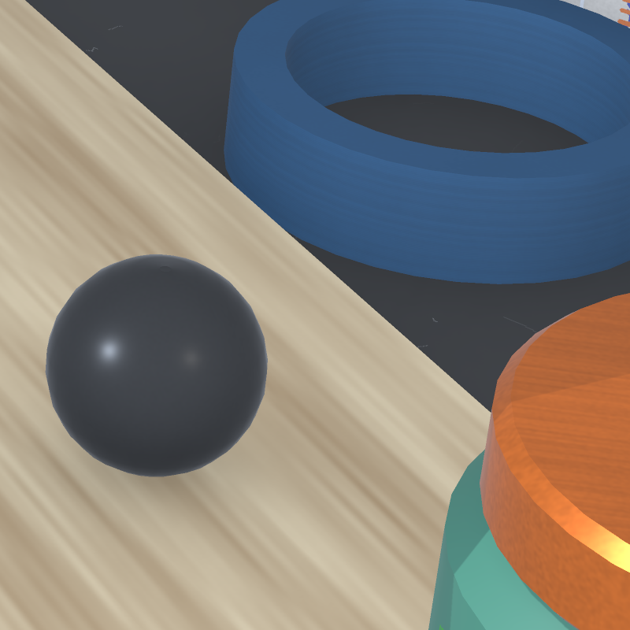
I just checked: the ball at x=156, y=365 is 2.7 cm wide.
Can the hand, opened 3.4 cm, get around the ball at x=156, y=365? yep
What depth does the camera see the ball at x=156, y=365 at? 33.2 cm
